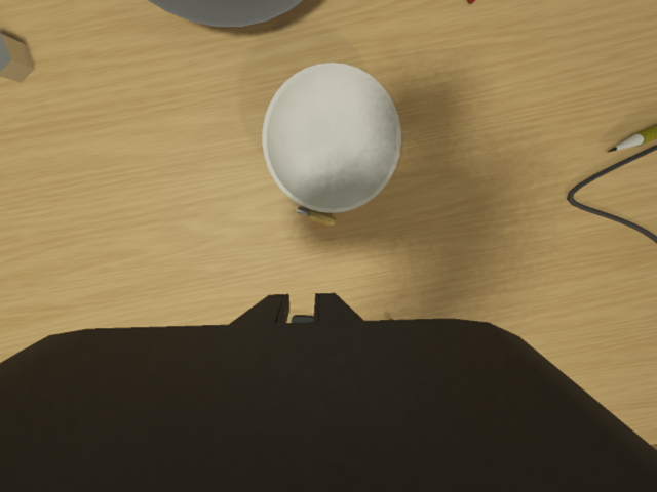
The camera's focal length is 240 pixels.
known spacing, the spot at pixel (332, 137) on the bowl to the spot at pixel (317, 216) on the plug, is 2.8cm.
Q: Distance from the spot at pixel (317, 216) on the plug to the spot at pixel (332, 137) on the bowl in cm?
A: Using the given value, 2.8cm.
